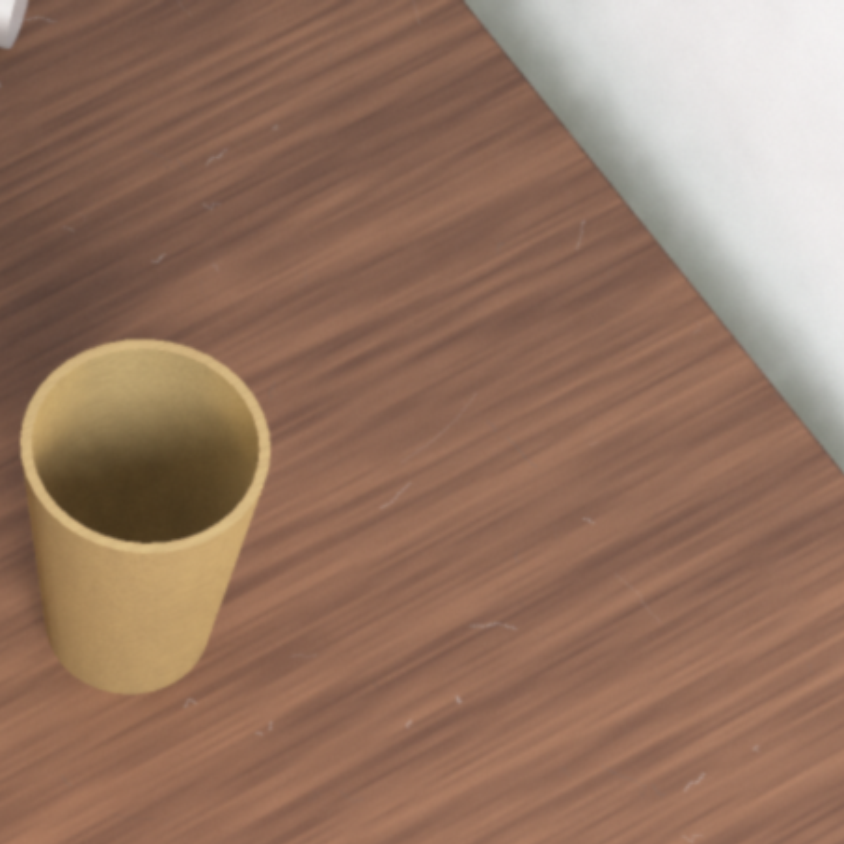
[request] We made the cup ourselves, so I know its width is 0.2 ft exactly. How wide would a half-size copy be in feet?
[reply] 0.1 ft.
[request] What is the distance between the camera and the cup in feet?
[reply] 4.7 ft.
